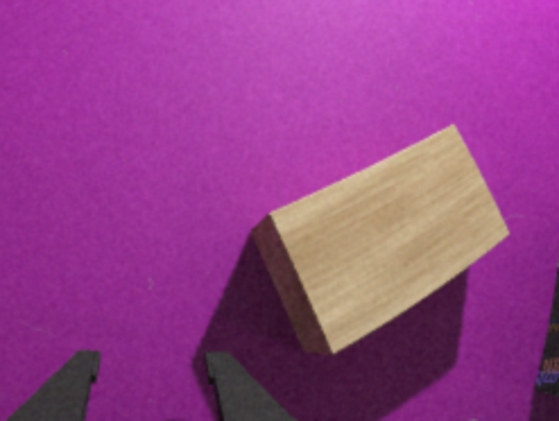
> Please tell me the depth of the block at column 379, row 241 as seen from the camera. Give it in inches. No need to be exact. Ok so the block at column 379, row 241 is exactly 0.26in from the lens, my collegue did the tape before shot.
0.26in can't be right. It looks like about 7in.
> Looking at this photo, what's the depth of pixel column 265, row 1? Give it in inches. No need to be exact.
9in
